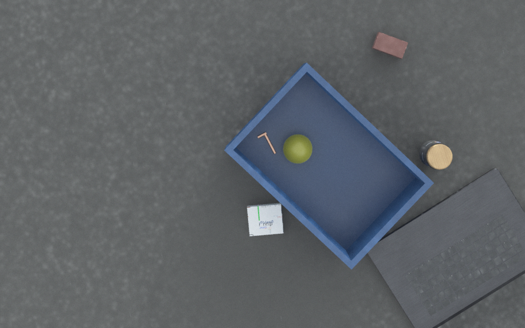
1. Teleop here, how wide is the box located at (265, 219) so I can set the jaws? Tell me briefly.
Approximately 8 centimeters.
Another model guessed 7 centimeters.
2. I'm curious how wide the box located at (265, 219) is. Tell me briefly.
The box located at (265, 219): about 8 centimeters.
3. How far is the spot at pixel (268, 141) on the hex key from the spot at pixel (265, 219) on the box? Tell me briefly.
Close to 18 centimeters.
